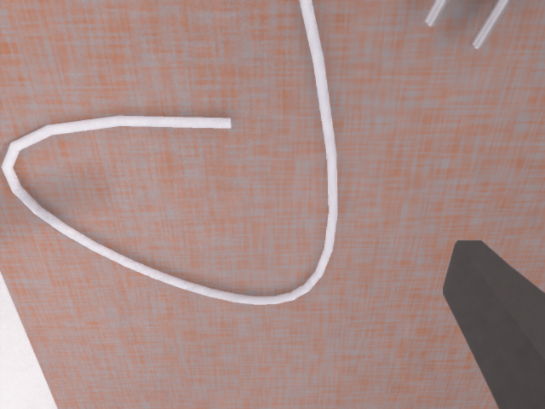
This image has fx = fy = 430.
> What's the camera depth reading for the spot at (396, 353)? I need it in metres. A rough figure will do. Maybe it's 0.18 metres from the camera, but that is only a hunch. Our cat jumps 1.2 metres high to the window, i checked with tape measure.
The camera is 0.24 metres from the spot at (396, 353).
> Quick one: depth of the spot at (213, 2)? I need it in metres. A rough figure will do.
Depth: 0.15 metres.
